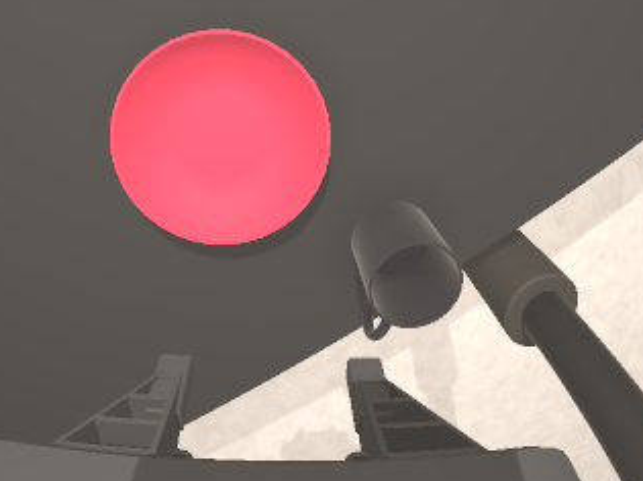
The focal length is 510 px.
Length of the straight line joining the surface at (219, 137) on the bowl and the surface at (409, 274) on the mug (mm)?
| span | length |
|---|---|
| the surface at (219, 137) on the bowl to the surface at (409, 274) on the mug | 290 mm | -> 290 mm
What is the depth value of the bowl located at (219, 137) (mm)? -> around 564 mm
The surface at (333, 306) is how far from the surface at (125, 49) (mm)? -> around 414 mm
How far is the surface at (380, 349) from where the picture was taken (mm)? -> around 2133 mm
